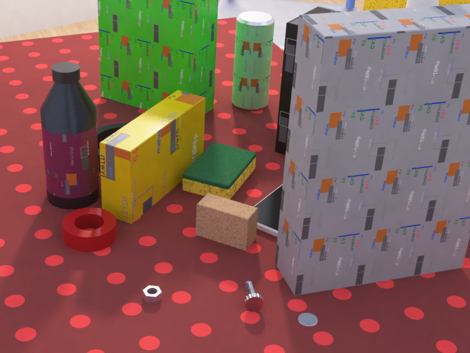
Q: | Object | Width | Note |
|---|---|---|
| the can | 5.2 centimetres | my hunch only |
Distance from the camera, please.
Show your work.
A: True span: about 5.2 cm
Edges: (234, 59), (271, 62)
Span in pixels = sqrt((271 - 234)^2 + (62 - 59)^2) = 37 px
Focal length: about 800 px
Distance from the camera = focal length * true span / span in pixels = 800 * 5.2 / 37 = 112.4 cm
